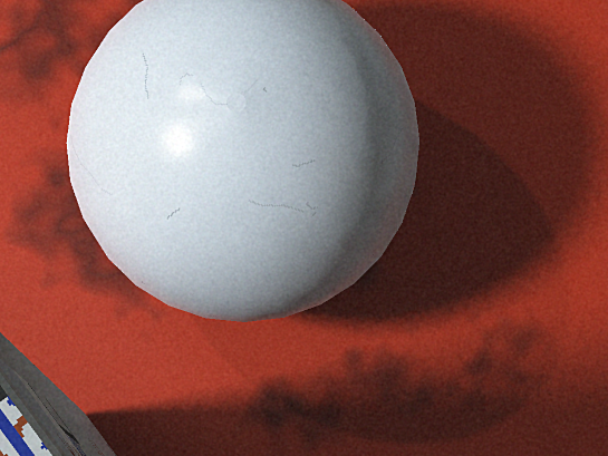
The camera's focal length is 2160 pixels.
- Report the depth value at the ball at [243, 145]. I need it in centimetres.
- The ball at [243, 145] is at a depth of 37.9 cm.
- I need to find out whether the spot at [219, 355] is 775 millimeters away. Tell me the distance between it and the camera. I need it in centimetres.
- The camera sees the spot at [219, 355] at a depth of 43.8 cm.
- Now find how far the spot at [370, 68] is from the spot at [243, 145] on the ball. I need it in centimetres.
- As the crow flies, the spot at [243, 145] on the ball to the spot at [370, 68] is 3 cm.
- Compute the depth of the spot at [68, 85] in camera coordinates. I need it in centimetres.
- The depth of the spot at [68, 85] is 44.9 cm.
